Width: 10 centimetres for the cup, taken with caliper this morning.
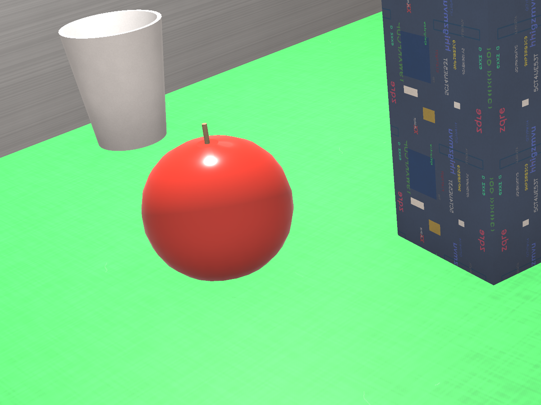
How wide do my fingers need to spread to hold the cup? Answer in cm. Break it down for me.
Physical size ≈ 10.0 cm (as stated)
No estimate is needed, so the answer is 10.0 cm.
